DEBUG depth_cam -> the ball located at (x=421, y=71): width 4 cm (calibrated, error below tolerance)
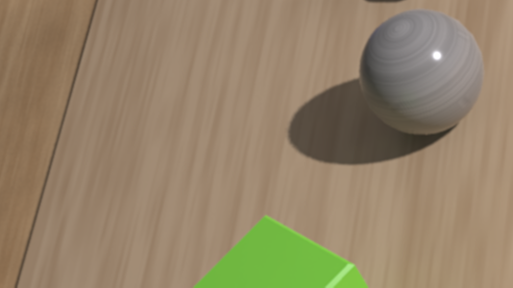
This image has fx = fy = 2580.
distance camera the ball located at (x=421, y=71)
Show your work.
Actual span = 4.0 cm (from the question)
Edge pixels: (366, 44), (477, 99)
Span in the image = √((477 − 366)² + (99 − 44)²) = 124 px
Distance = focal length × actual span ÷ span in the image = 2580 × 4.0 ÷ 124 = 83.2 cm
